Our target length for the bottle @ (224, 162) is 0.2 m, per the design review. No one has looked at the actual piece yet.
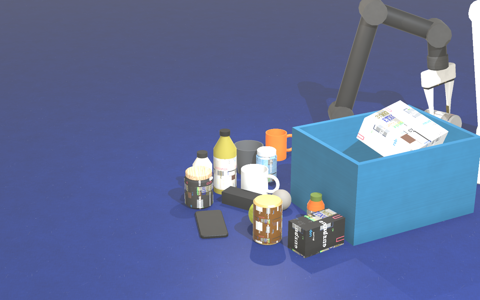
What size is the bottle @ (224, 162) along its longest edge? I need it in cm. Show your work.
Depth: about 241.1 cm
Opposite edges: (225, 128), (225, 189)
Size in the image = 189 - 128 = 61 px
Focal length: about 860 px
Real size = depth * size in the image / focal length = 241.1 * 61 / 860 = 17.1 cm
